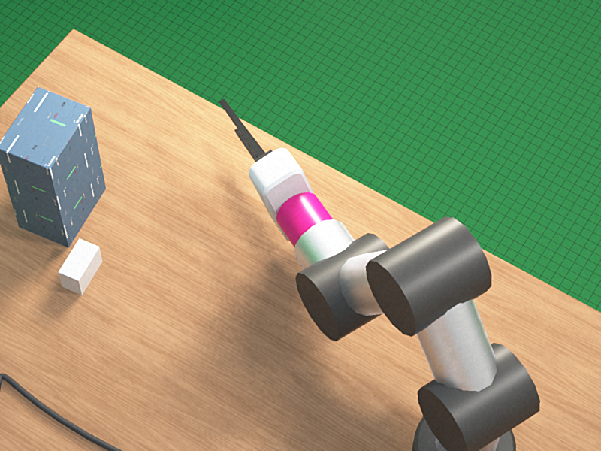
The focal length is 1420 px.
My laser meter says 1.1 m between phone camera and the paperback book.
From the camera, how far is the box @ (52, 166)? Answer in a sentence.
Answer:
The distance from the camera to the box @ (52, 166) is 1.51 m.
